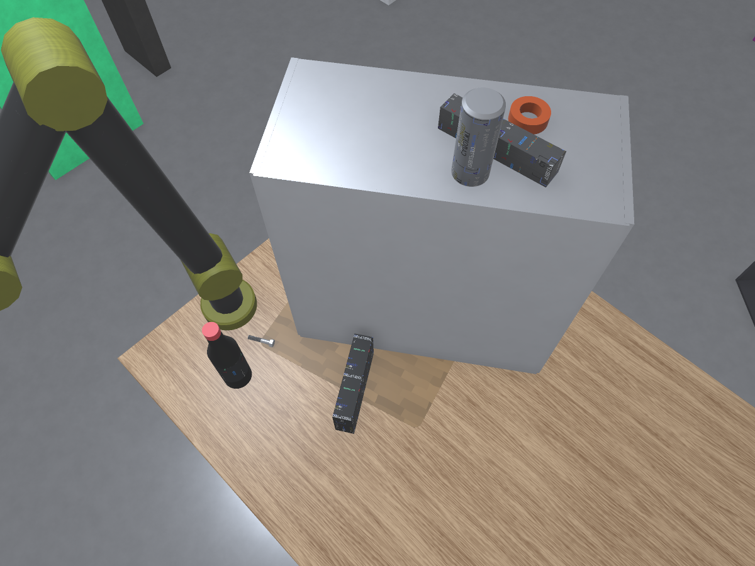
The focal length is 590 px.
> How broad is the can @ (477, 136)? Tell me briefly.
It measures about 5.2 cm.
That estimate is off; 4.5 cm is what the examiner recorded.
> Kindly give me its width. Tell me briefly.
4.5 cm wide.
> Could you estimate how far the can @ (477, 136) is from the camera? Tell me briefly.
It's 62.9 cm away.
